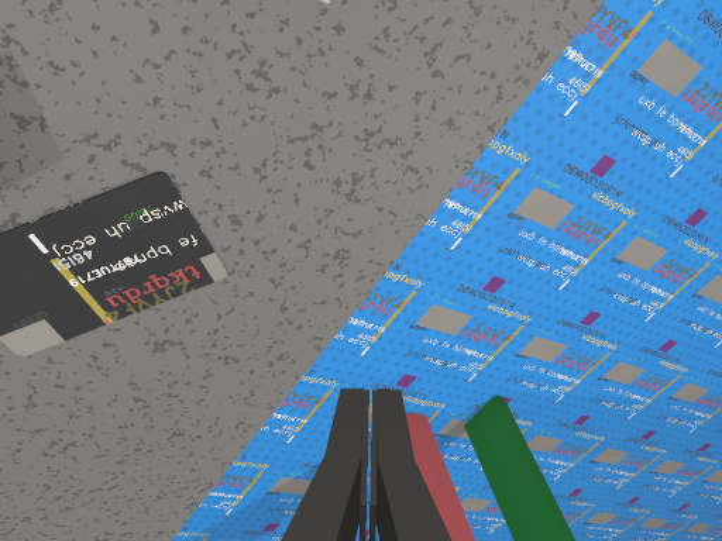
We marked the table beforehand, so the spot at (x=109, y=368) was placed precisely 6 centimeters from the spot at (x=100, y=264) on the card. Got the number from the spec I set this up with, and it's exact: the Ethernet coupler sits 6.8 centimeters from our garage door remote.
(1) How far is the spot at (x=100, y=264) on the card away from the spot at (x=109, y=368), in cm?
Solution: 6 cm
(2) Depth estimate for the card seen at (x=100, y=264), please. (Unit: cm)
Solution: about 25.6 cm
